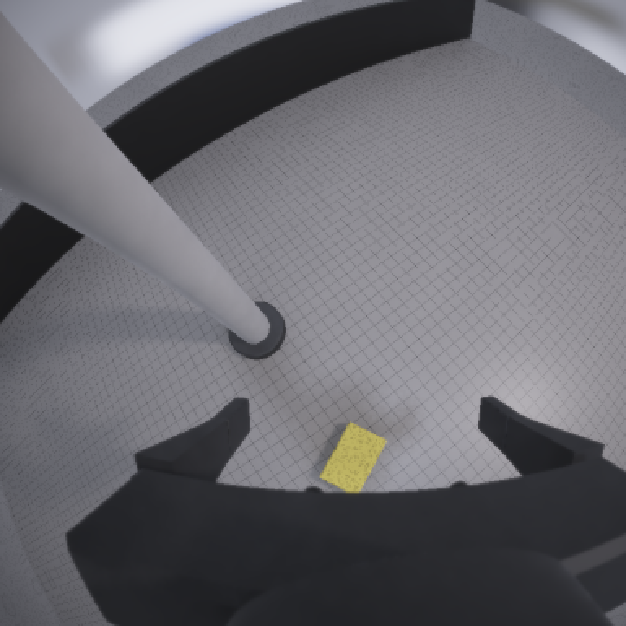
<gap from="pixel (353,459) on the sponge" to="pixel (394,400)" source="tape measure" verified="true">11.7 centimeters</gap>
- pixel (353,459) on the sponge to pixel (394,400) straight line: 11.7 centimeters
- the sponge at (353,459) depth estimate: 46.2 centimeters
